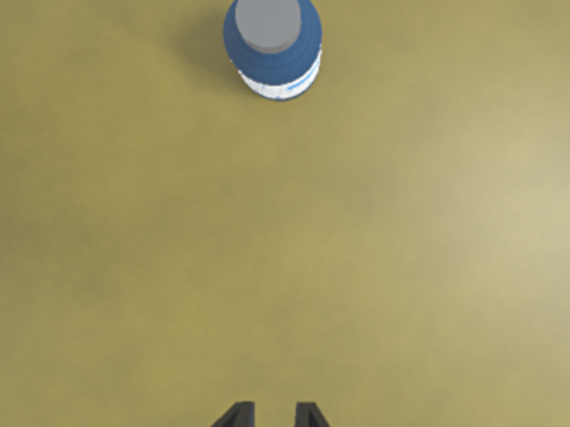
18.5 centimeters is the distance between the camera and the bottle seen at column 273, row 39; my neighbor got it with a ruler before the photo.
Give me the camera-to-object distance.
The camera is 18.5 centimeters from the bottle seen at column 273, row 39.
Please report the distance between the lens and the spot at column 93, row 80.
The camera is 26.8 centimeters from the spot at column 93, row 80.
